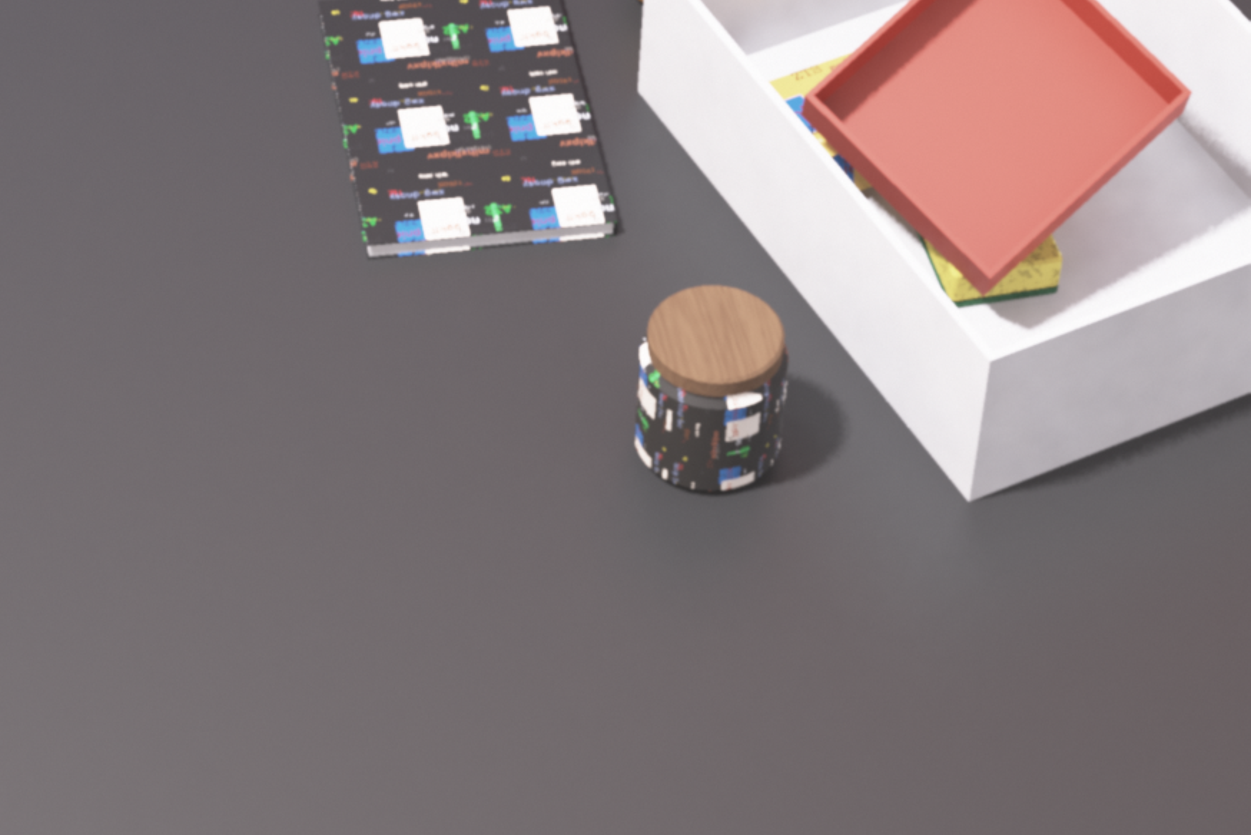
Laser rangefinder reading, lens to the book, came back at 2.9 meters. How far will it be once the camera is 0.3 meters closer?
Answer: That would be 2.6 meters.
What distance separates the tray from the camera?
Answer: It's 2.8 meters away.
